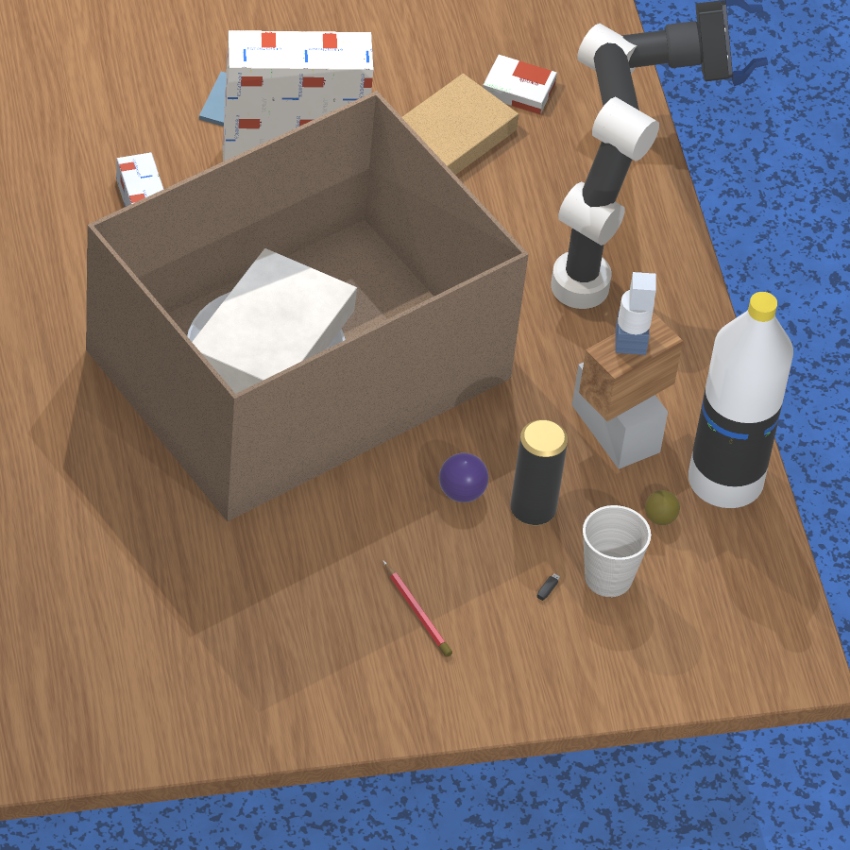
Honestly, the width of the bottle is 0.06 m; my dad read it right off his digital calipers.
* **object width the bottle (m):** 0.06
